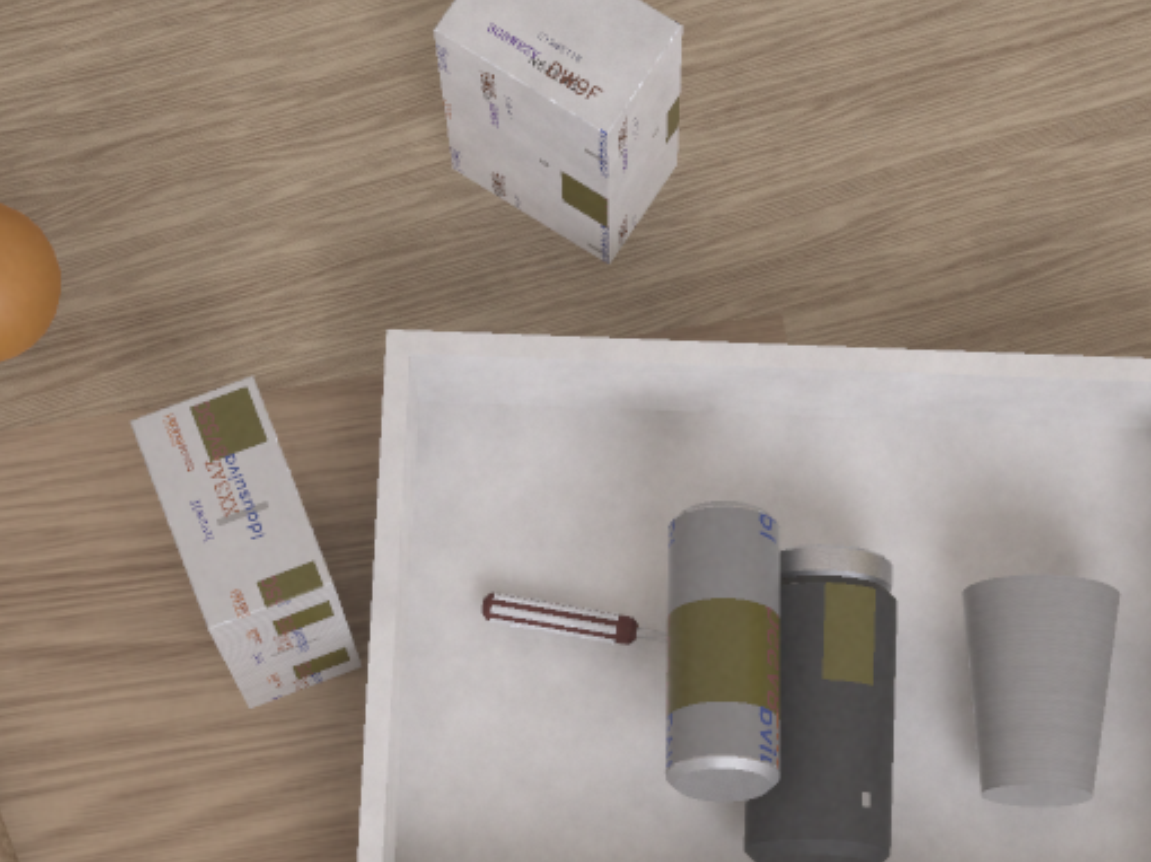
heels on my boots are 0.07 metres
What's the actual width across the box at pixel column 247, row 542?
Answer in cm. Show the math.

Distance ≈ 143.4 cm
Edge pixels: (186, 566), (307, 520)
Apparent span = sqrt((307 - 186)^2 + (566 - 520)^2) = 129 px
Focal length ≈ 3210 px
True span = distance * apparent span / focal length = 143.4 * 129 / 3210 = 5.8 cm
